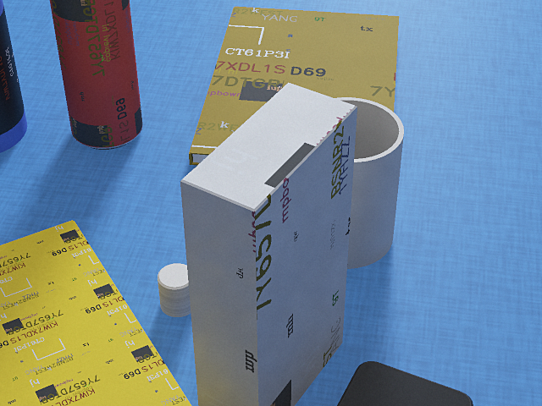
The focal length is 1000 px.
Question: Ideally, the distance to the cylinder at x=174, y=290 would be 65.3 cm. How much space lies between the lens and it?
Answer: 59.2 cm

